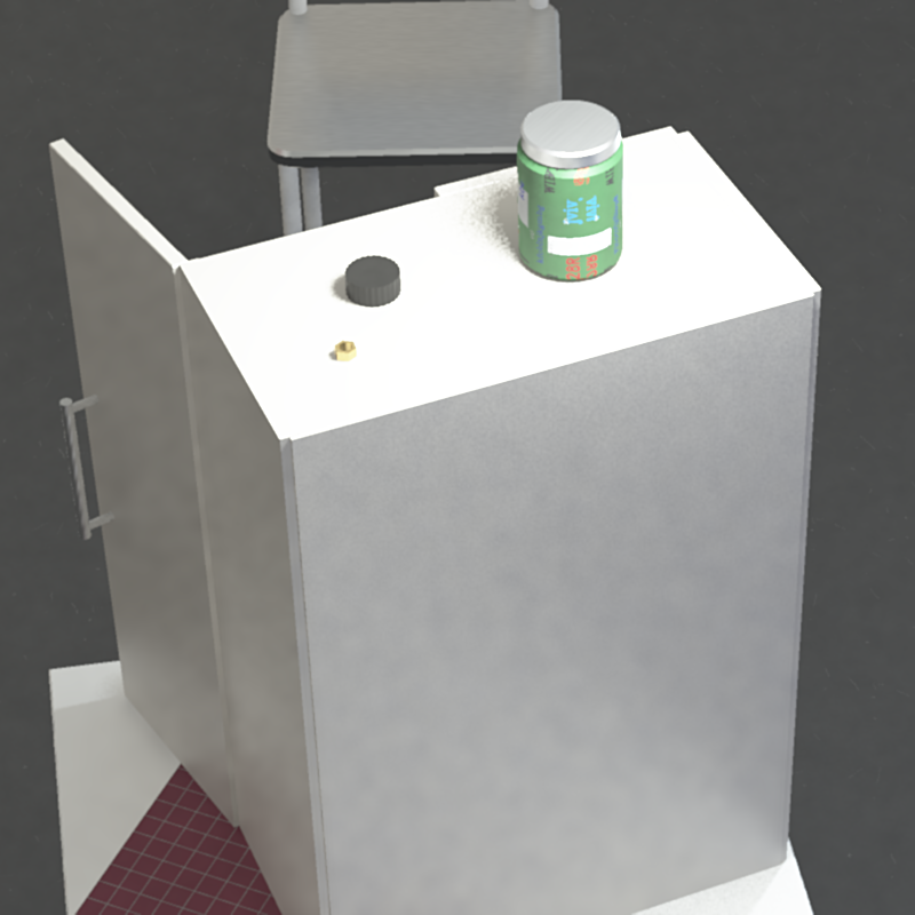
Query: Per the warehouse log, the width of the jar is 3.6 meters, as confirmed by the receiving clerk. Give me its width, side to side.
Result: I think there's been a mix-up: it looks like 0.08 meters, not 3.6 meters.
